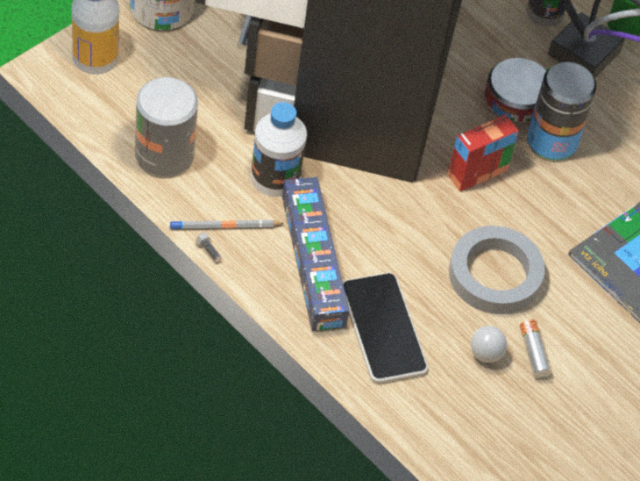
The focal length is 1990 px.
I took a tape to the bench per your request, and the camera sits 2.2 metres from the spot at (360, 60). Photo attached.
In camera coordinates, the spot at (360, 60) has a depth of 2.2 metres.
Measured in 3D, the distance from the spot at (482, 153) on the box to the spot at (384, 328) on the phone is 0.25 metres.
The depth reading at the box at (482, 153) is 2.31 metres.
